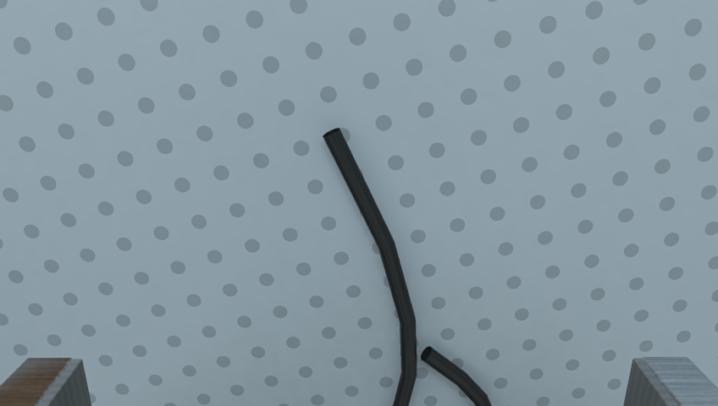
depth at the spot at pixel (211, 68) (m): 0.177
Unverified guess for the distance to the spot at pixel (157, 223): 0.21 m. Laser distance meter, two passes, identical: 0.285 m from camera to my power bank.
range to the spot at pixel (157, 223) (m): 0.196
